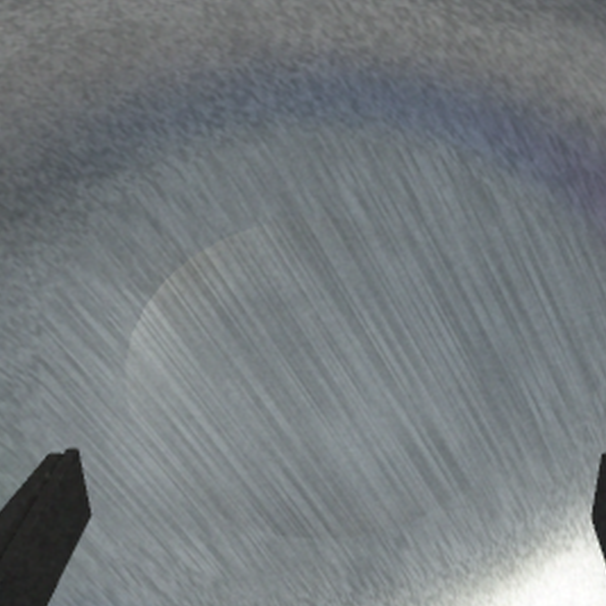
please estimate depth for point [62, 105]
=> Approx. 12cm
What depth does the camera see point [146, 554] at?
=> Approx. 18cm
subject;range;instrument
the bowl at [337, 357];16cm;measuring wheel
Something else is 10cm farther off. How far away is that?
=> 26cm
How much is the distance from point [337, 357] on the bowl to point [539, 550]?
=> Approx. 6.9cm
